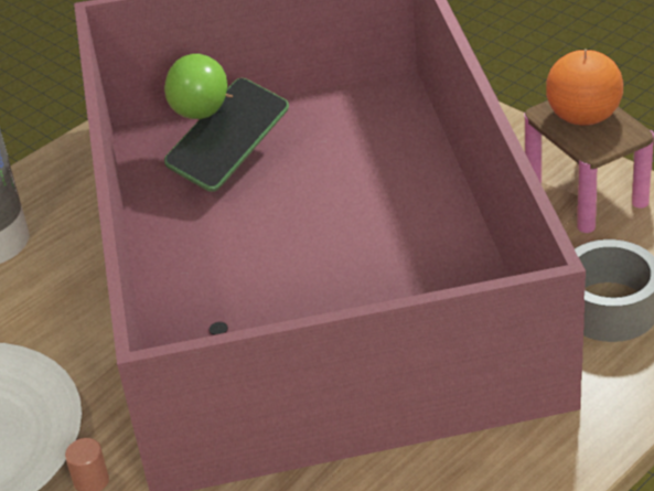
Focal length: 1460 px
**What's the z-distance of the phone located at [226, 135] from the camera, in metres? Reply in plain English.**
The phone located at [226, 135] sits about 1.64 m away.

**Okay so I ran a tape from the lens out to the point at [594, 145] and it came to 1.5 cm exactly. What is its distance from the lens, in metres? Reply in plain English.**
That 1.5 cm doesn't fit this picture. I'd estimate 1.5 m.

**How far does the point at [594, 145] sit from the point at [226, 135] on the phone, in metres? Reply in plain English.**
I get 0.41 m.

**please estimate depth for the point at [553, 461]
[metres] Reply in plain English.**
The camera is 1.3 m from the point at [553, 461].

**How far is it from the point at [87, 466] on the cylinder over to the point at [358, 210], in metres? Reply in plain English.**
~0.45 m

